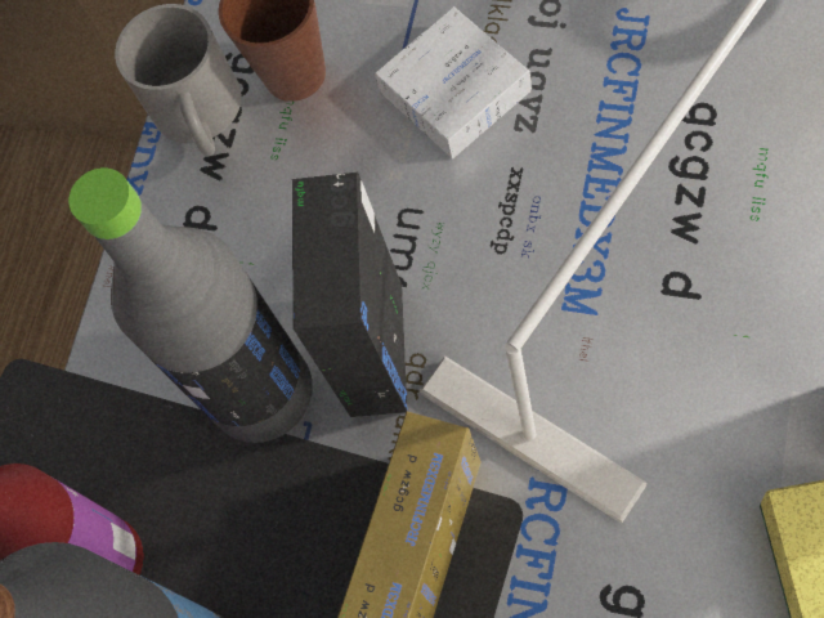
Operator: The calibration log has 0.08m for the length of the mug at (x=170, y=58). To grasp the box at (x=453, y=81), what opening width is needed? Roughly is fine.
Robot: 0.07m
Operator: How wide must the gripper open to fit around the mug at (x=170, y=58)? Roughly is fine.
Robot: 0.05m wide.
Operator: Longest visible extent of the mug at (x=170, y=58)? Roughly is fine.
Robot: 0.08m end to end.
